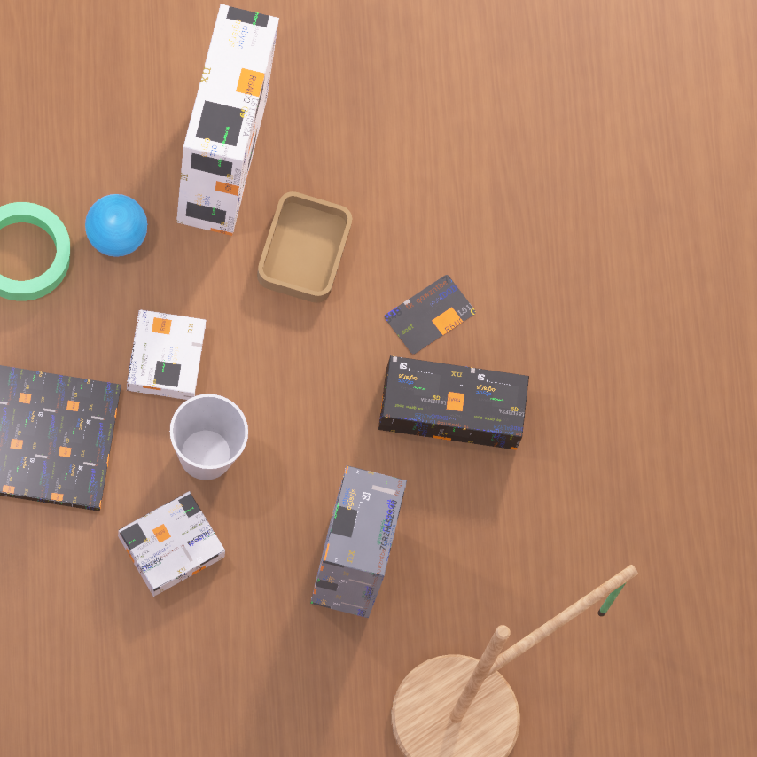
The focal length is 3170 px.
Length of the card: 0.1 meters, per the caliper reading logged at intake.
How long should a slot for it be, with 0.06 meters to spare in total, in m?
That comes to 0.16 meters.

